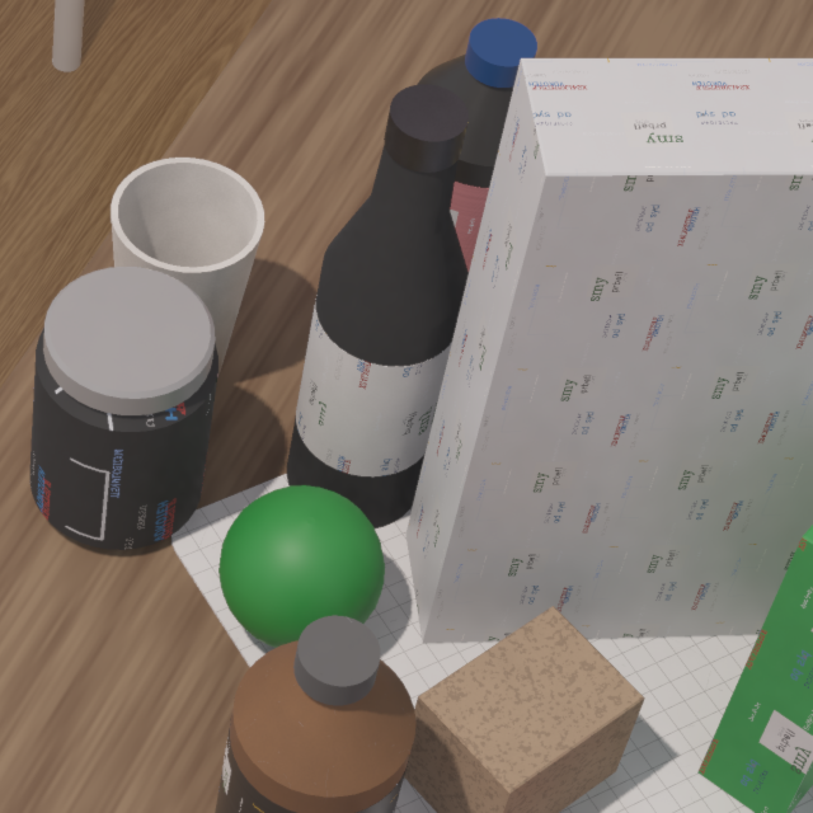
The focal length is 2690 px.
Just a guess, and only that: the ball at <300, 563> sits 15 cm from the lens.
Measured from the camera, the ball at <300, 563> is 108.9 cm away.
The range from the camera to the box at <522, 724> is 105.6 cm.
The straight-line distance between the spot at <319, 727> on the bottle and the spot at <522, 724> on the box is 11.8 cm.
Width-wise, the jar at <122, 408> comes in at 7.4 cm.
